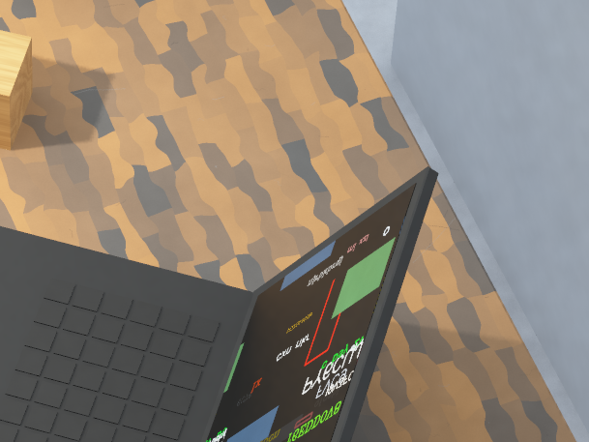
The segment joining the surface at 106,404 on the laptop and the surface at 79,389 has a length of 2 centimetres.
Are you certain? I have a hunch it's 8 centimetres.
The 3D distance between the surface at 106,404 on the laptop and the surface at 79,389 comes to 2 centimetres.
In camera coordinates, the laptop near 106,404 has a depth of 225 centimetres.
